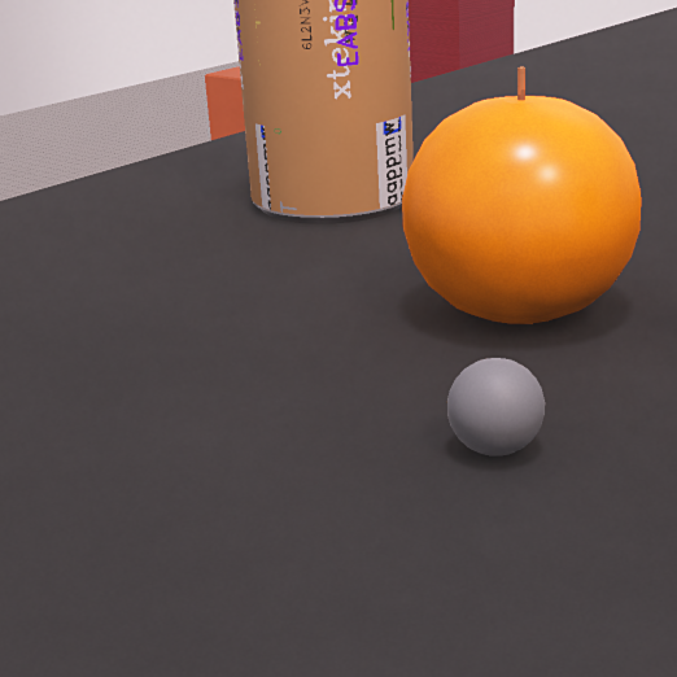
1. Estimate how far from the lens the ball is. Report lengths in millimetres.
327 millimetres.
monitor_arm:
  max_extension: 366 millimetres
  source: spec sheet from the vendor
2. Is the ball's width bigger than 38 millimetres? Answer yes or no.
No.
